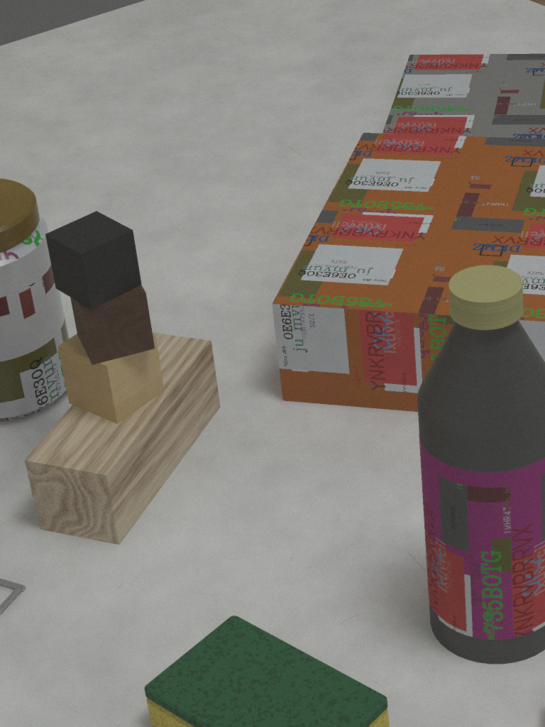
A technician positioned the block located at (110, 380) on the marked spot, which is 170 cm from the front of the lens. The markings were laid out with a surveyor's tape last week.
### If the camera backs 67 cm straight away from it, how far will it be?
237 cm.

